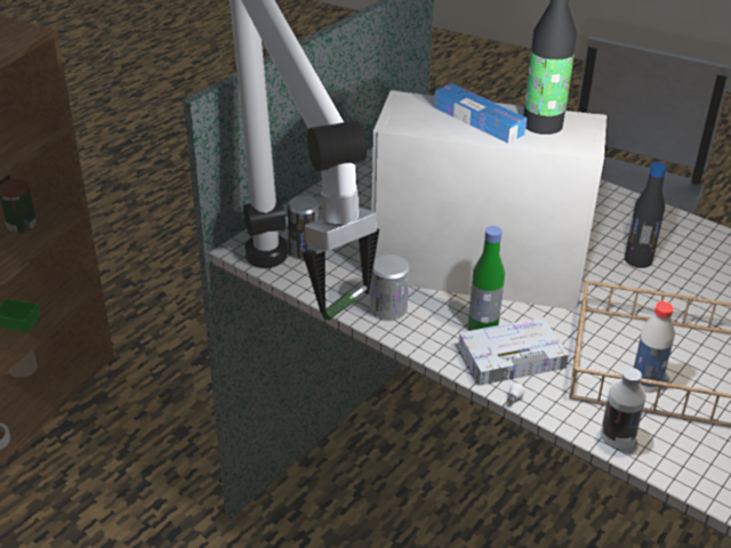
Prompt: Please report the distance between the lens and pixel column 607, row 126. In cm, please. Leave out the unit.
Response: 323

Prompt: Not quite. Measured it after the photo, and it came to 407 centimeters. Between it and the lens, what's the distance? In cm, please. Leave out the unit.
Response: 407

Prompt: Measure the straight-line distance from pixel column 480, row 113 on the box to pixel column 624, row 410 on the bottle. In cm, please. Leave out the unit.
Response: 75

